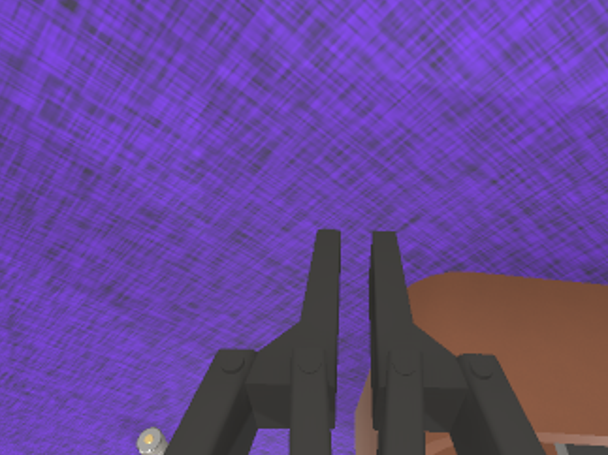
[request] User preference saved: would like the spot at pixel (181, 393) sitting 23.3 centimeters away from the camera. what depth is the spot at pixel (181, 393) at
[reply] 25.8 centimeters
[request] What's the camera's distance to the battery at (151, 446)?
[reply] 28.2 centimeters
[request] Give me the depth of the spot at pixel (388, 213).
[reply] 15.3 centimeters
